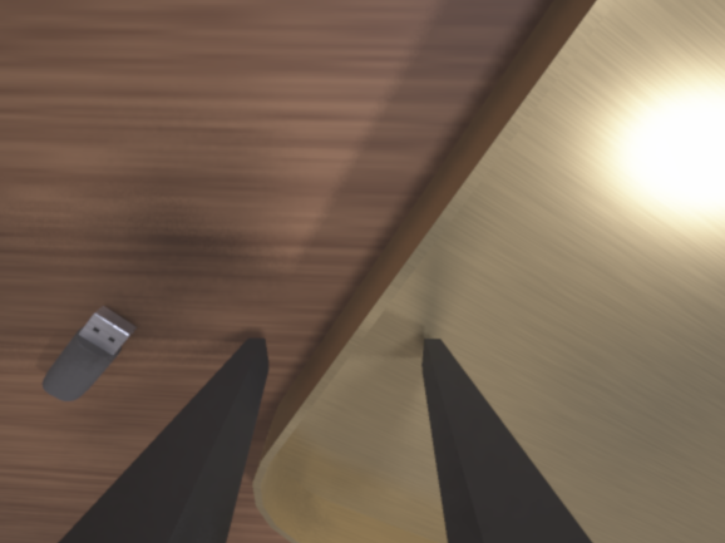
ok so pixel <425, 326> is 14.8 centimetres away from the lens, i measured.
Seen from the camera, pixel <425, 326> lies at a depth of 14.8 centimetres.
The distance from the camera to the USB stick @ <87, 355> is 15.3 centimetres.
